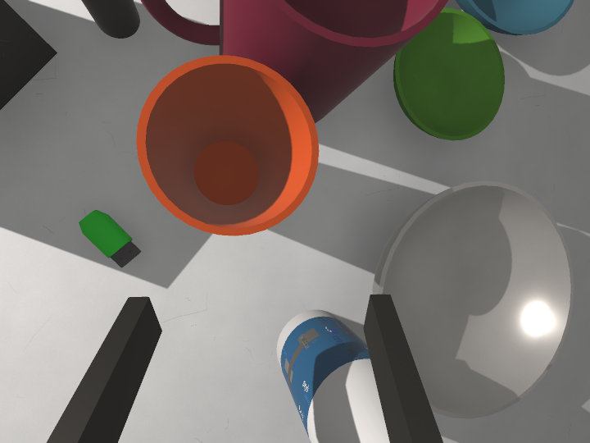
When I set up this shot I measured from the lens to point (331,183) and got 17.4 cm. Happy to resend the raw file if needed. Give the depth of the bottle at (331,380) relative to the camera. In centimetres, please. About 11 centimetres
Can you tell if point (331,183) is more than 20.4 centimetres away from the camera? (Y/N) N
